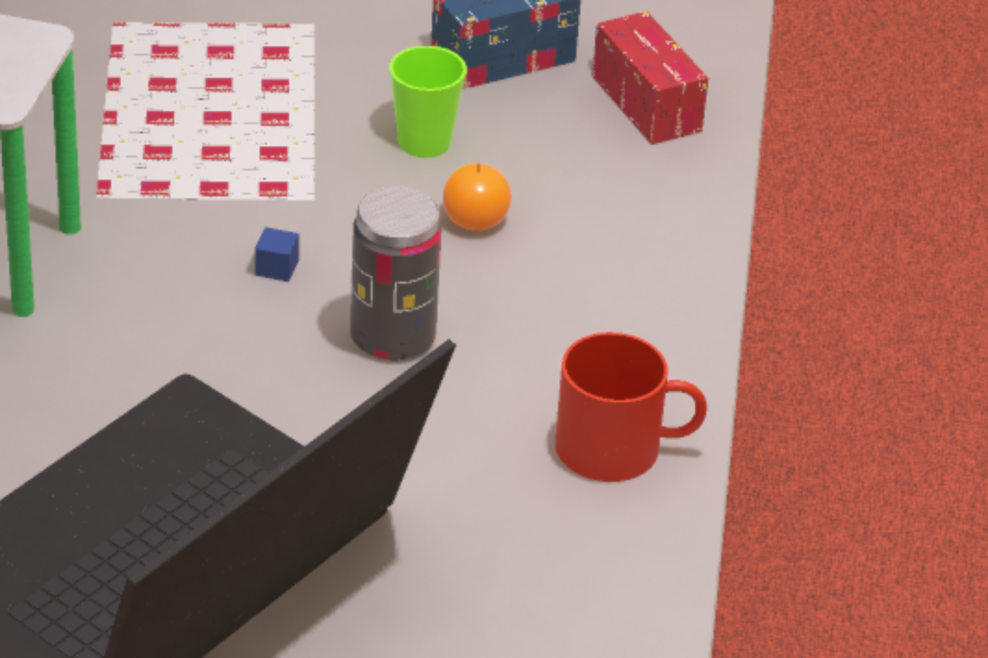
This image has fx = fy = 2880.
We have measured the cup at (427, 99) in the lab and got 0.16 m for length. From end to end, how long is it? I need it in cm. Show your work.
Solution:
Actual size = 16.0 cm (your figure)
So the length is 16.0 cm.
